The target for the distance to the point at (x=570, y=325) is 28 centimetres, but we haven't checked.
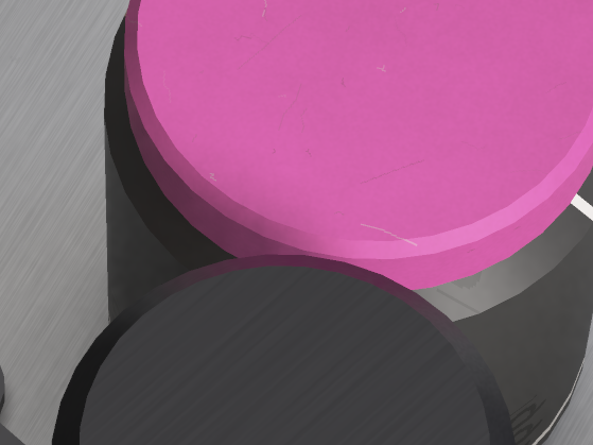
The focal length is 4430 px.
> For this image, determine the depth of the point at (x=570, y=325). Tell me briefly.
The point at (x=570, y=325) sits about 72 centimetres away.
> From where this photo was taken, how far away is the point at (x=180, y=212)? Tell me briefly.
That's 68.4 centimetres.
